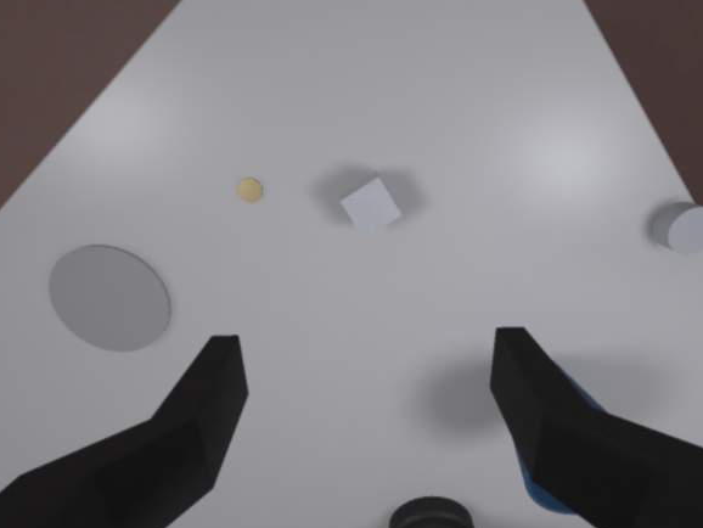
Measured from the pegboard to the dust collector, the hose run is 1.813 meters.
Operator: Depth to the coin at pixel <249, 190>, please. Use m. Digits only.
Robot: 0.299
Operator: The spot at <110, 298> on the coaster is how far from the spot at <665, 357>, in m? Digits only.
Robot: 0.475
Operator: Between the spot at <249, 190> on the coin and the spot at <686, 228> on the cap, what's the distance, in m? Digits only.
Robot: 0.318
